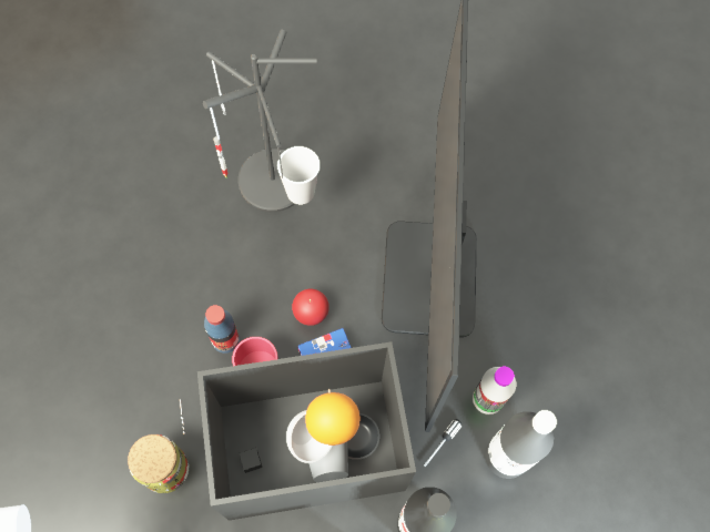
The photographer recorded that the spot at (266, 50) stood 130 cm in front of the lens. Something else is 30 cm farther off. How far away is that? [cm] Going by the figure you gave, it's 160 cm.
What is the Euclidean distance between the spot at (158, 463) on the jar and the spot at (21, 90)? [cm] Straight-line distance, the spot at (158, 463) on the jar to the spot at (21, 90): 61.5 cm.
